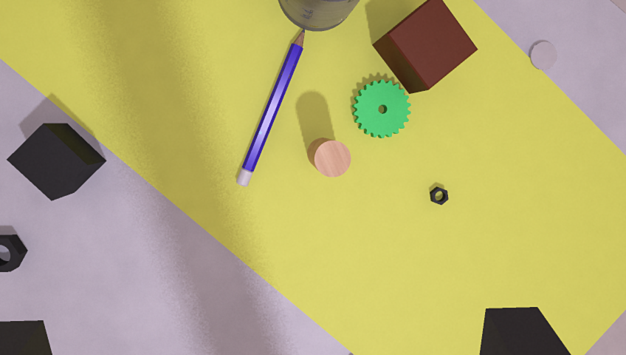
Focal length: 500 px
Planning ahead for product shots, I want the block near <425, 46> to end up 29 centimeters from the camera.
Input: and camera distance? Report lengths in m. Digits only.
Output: 0.348
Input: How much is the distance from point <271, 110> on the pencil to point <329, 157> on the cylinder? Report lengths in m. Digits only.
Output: 0.074
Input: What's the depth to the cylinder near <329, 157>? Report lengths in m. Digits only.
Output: 0.338
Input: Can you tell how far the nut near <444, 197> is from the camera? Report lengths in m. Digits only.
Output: 0.411
